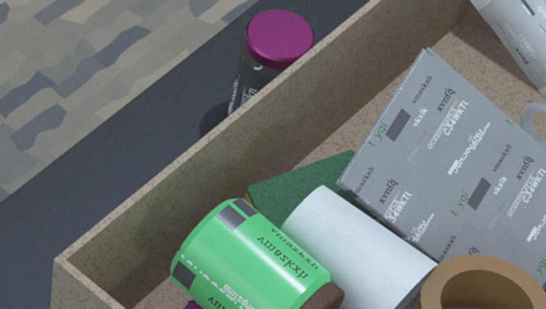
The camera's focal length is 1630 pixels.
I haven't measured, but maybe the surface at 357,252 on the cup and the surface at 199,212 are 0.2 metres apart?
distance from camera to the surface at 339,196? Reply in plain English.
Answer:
In camera coordinates, the surface at 339,196 has a depth of 1.37 metres.
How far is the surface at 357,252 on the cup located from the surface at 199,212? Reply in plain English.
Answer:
The 3D distance between the surface at 357,252 on the cup and the surface at 199,212 comes to 0.17 metres.
